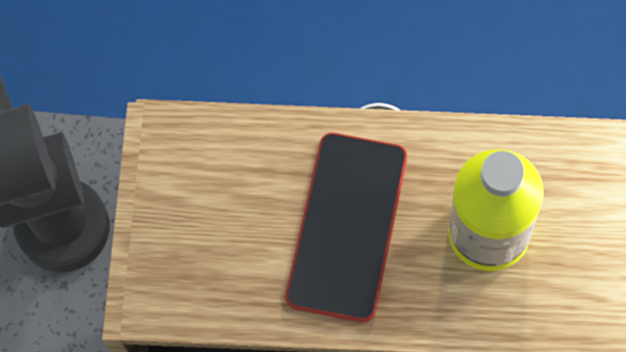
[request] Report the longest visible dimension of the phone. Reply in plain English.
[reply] Roughly 14.8 centimetres at its longest.
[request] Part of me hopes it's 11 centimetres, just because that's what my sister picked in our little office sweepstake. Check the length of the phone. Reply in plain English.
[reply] About 14.8 centimetres.
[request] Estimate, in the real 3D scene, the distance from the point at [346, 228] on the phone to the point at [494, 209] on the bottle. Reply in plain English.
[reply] About 15.9 centimetres, straight-line.
